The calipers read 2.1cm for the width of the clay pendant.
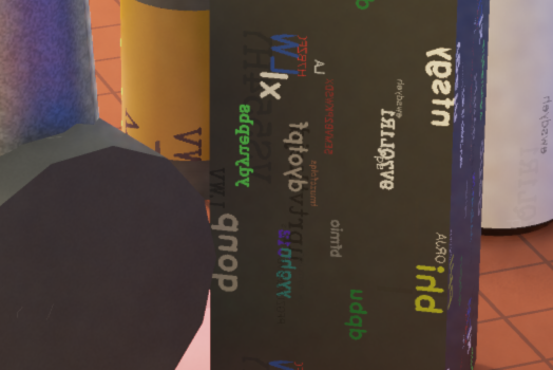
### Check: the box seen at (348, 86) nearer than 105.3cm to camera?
yes

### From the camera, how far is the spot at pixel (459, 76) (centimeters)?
89.6cm

